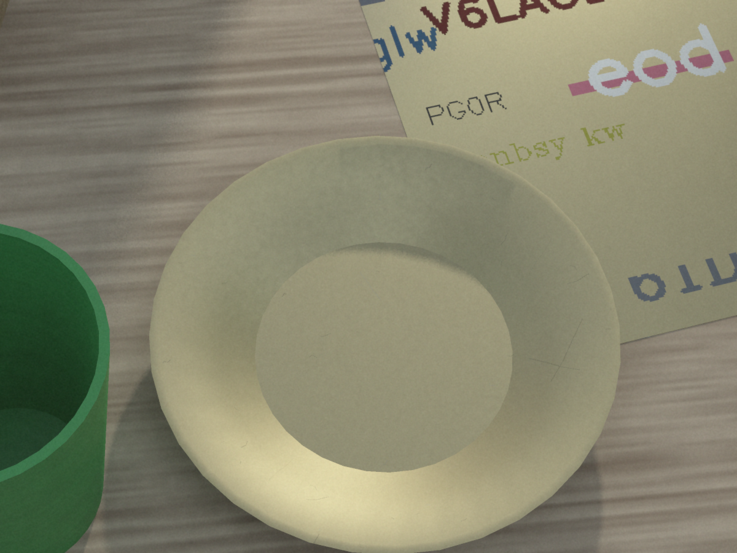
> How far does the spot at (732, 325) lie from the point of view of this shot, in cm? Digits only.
57.9
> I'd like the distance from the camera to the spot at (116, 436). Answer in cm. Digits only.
55.2
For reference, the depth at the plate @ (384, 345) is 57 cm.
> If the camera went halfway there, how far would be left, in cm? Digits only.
28.5
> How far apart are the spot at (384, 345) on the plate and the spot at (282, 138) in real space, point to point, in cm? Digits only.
9.5
